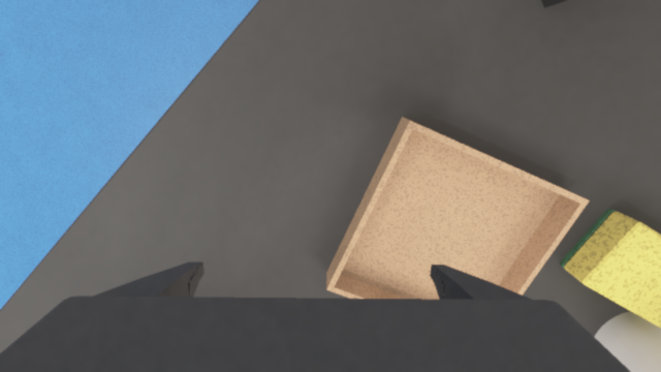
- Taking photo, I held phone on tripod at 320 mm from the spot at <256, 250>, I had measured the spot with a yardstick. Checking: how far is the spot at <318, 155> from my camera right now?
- About 291 mm.
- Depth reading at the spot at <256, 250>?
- 320 mm.
